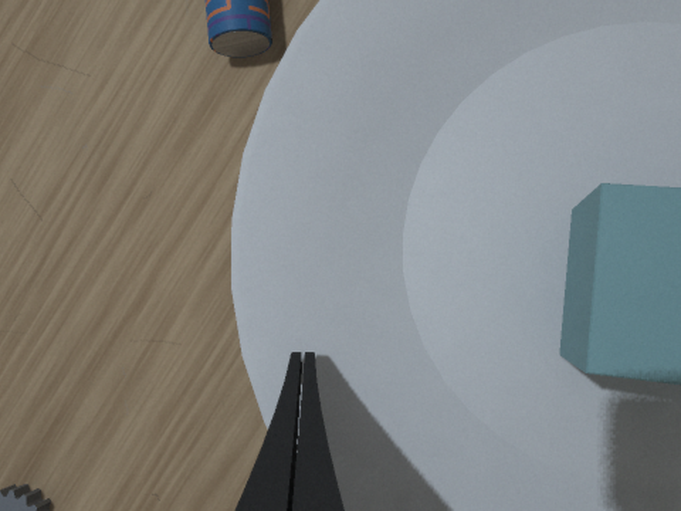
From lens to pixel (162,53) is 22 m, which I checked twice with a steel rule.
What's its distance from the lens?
I think there's been a mix-up: it looks like 21.8 cm, not 22 m.
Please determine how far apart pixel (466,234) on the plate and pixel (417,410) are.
Approx. 5.6 cm.
